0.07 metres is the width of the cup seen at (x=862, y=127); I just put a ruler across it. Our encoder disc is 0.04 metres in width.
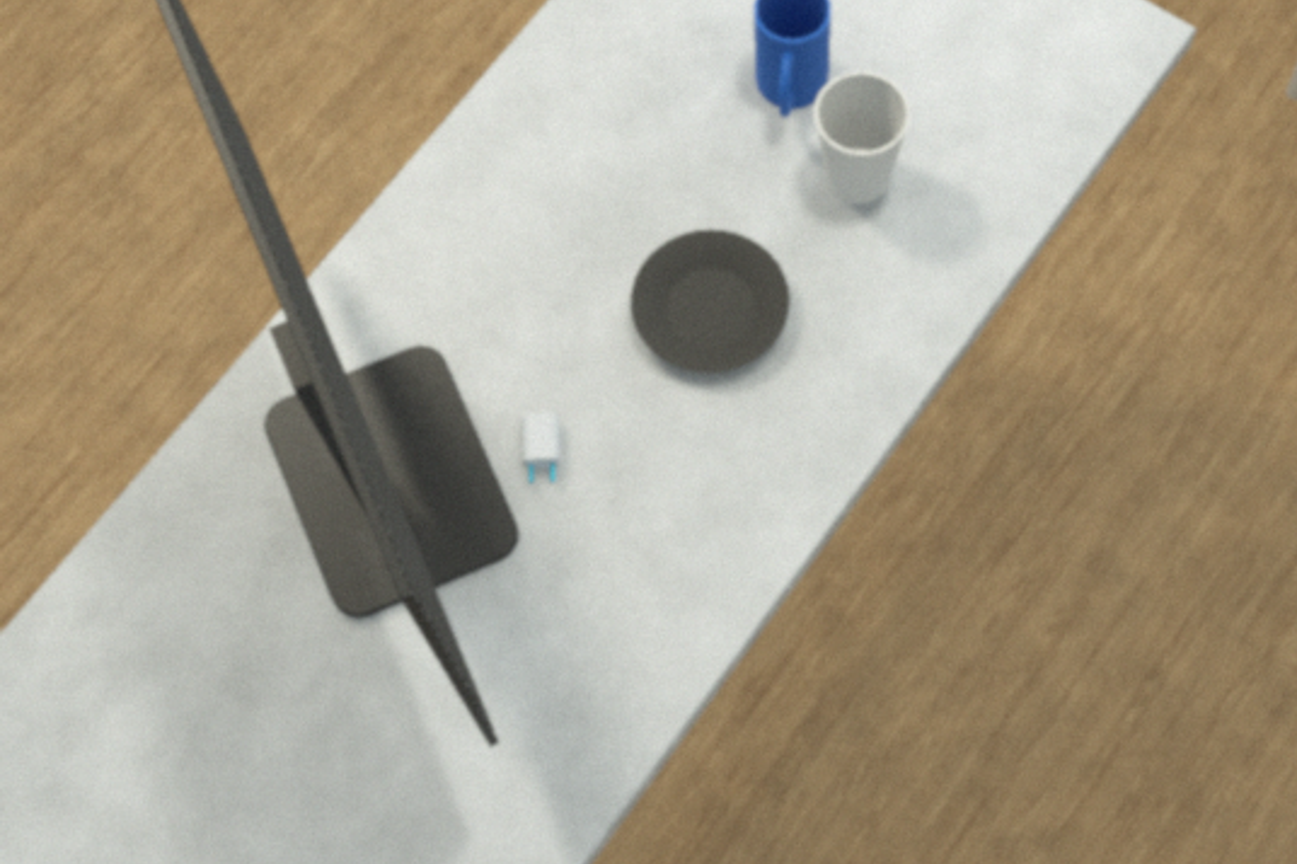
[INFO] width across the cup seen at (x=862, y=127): 0.07 metres
